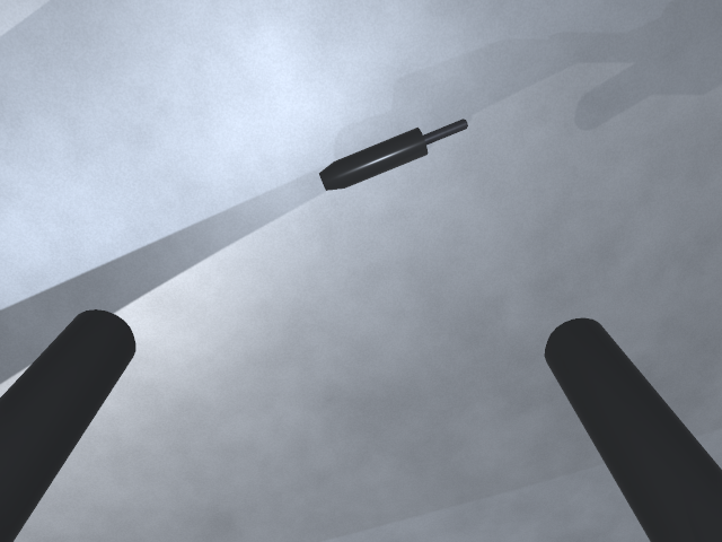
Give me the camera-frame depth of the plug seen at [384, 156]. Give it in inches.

The plug seen at [384, 156] sits about 6.7 inches away.

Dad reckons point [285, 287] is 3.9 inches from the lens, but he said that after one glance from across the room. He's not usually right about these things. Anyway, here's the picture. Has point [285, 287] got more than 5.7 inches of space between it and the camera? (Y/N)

Y

